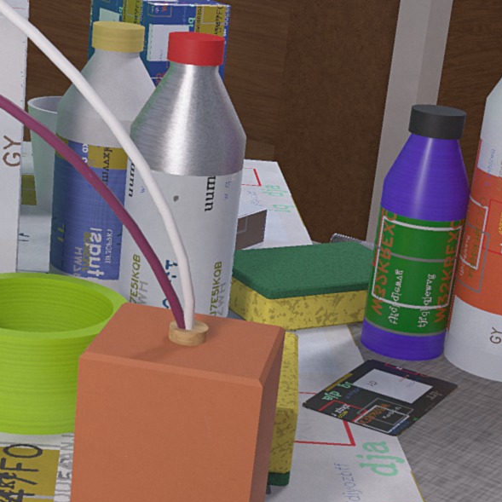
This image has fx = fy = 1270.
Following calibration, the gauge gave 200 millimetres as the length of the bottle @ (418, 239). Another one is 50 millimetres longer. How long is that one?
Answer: 250 millimetres
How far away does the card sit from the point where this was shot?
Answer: about 931 millimetres
